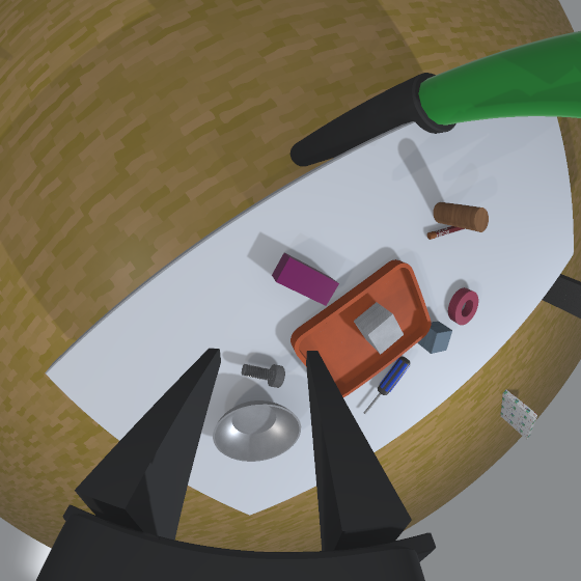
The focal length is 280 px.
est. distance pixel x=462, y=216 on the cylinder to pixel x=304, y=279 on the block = 21.9 centimetres
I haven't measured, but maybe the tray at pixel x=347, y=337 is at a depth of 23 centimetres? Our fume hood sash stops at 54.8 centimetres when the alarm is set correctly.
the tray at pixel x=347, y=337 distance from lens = 37.4 centimetres
